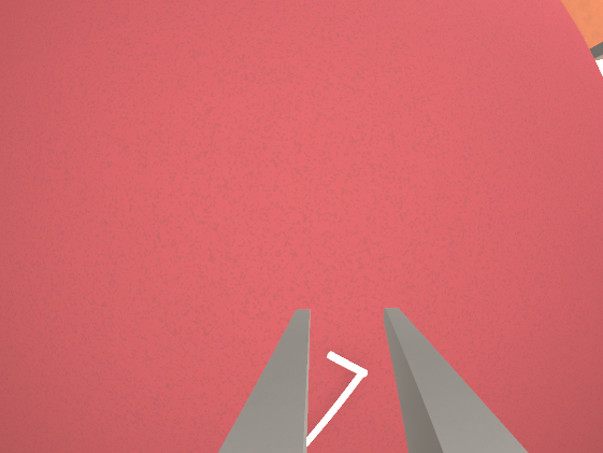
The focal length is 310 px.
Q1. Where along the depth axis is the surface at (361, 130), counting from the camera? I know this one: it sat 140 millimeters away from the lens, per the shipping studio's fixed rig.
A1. 140 millimeters

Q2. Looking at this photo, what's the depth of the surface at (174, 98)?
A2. 134 millimeters

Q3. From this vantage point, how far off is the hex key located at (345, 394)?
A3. 134 millimeters

